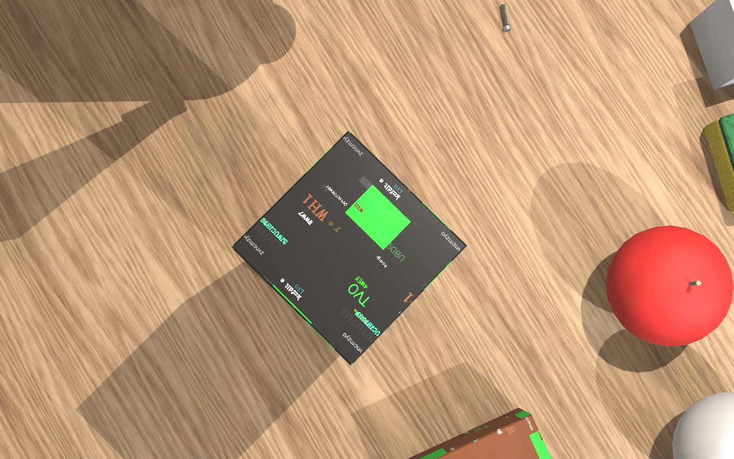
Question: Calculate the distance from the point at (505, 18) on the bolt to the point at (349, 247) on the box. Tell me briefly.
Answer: 260 millimeters

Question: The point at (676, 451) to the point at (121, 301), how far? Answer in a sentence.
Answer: They're about 339 millimeters apart.

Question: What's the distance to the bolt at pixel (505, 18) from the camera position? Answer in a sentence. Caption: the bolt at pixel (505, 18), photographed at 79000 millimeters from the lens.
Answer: It looks closer to 541 millimeters, so I'd double-check that 79000 millimeters.

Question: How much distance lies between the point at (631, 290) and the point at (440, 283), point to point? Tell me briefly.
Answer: Around 113 millimeters.

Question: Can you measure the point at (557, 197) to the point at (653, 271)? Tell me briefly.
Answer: roughly 86 millimeters

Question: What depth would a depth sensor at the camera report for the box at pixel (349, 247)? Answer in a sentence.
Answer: It's about 344 millimeters away.

